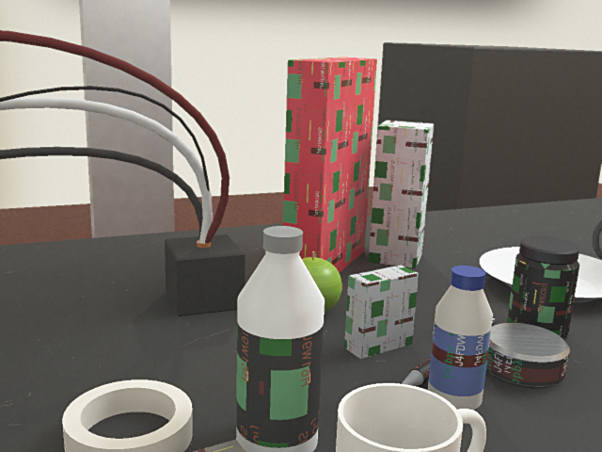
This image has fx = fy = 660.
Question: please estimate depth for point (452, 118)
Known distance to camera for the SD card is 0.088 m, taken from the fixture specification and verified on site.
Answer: Point (452, 118) has a depth from the camera of 2.153 m.

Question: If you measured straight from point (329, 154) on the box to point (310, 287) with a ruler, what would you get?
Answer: The segment joining point (329, 154) on the box and point (310, 287) has a length of 0.365 m.

